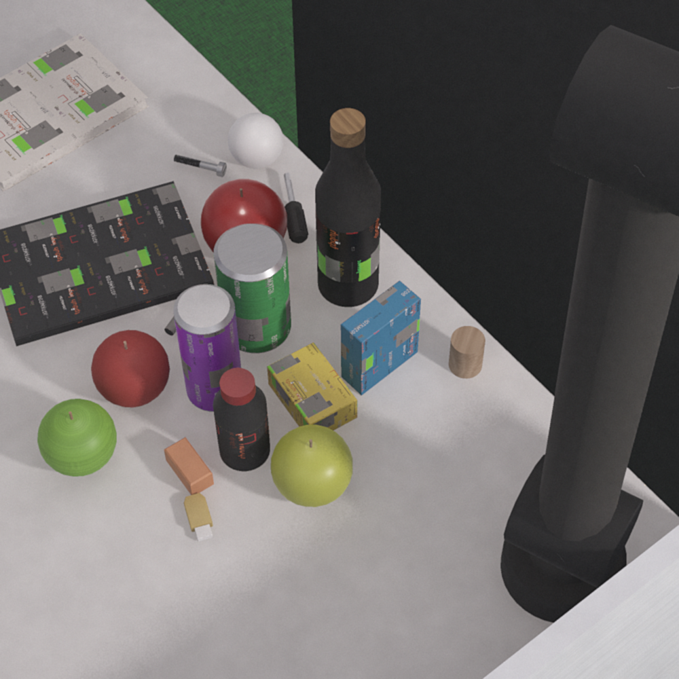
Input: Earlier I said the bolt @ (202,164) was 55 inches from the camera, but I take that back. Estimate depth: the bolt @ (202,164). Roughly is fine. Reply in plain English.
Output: The depth is 62 inches.
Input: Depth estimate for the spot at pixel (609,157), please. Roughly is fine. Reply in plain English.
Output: The depth is 31 inches.
